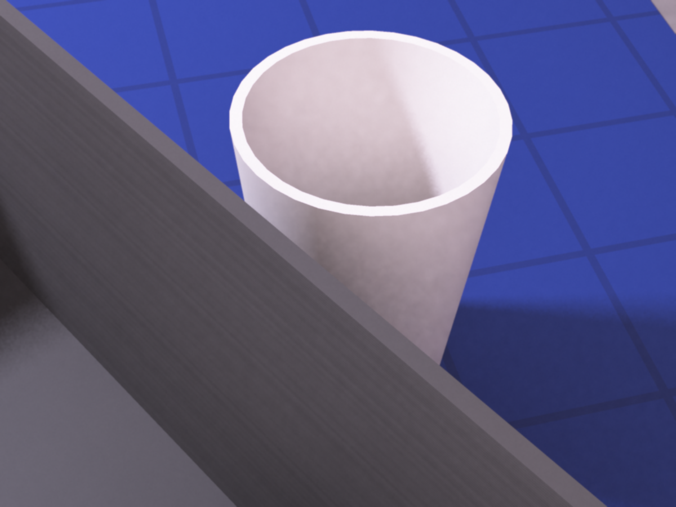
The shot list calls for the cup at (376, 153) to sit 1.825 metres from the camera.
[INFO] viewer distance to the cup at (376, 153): 0.346 metres
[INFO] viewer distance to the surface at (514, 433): 0.208 metres
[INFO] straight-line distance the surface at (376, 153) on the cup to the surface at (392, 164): 0.006 metres
